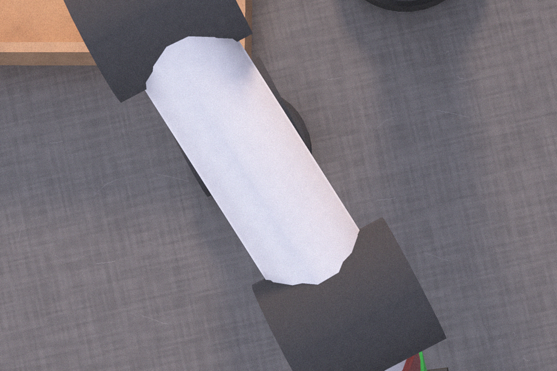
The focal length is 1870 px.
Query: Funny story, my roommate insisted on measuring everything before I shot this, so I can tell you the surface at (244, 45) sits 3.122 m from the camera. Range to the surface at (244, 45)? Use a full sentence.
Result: Along the camera's viewing axis, the surface at (244, 45) is 3.122 m out.
